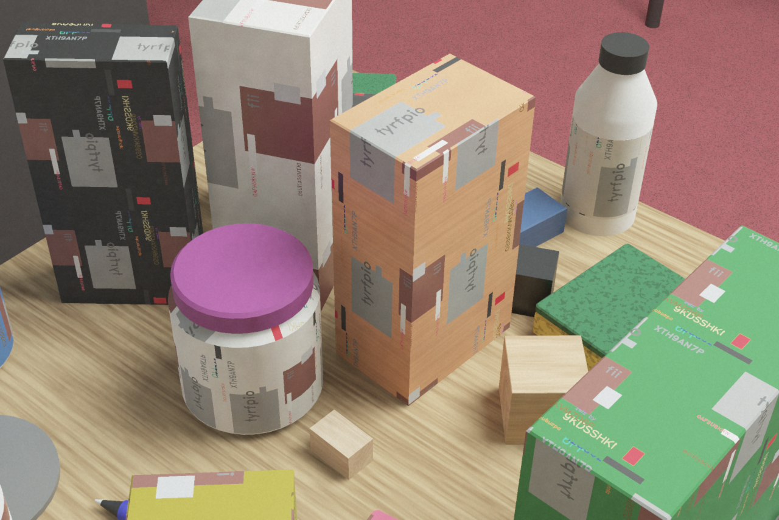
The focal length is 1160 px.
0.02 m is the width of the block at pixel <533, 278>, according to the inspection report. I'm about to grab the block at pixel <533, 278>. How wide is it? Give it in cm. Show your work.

Actual span ~ 2.0 cm, as given
So the width is 2.0 cm.
